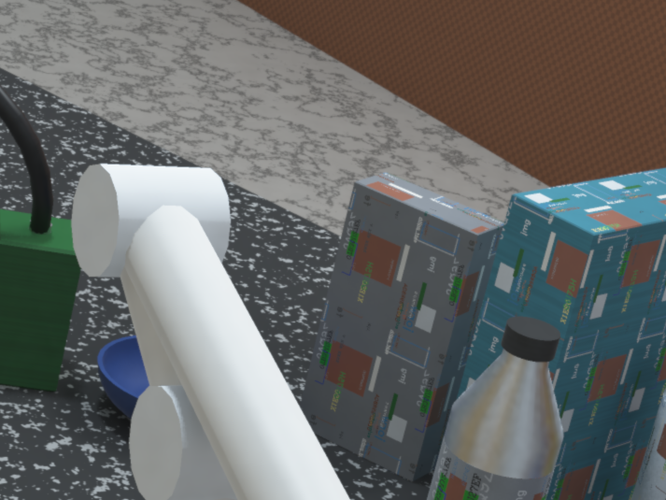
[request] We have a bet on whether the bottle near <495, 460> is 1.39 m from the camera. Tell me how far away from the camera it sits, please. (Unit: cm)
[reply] 123.9 cm
